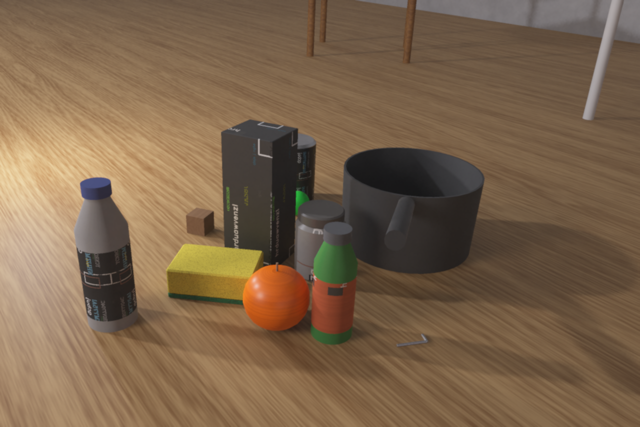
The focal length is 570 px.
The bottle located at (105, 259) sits 597 millimetres from the camera.
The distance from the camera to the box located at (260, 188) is 718 millimetres.
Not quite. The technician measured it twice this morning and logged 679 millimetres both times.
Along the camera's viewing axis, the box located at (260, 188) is 679 millimetres out.
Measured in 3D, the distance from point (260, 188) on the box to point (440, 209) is 221 millimetres.
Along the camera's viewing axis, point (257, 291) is 586 millimetres out.
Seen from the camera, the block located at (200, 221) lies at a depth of 795 millimetres.
